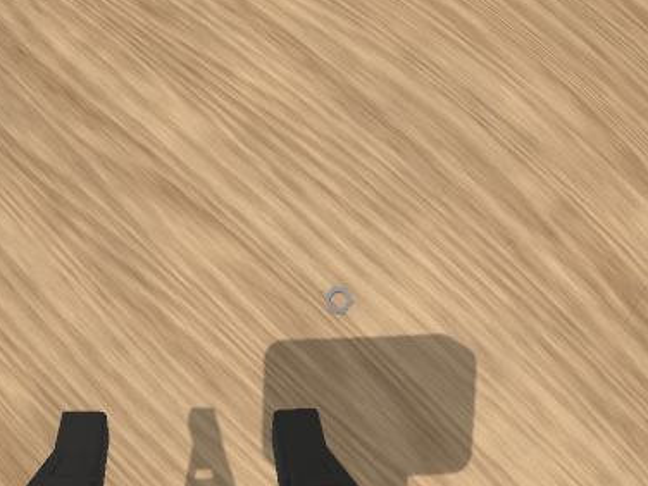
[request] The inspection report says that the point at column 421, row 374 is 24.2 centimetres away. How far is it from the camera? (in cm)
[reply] According to the information above, 24.2 cm.
